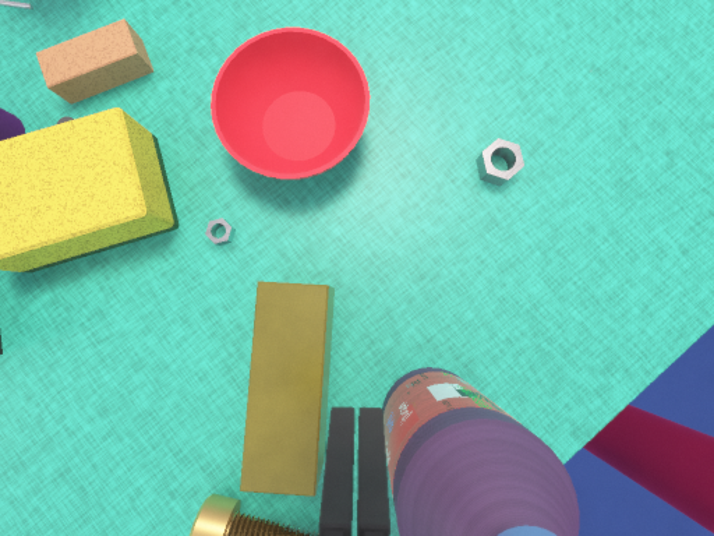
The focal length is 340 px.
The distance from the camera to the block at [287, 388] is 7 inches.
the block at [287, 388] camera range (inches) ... 7
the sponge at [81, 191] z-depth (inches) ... 8
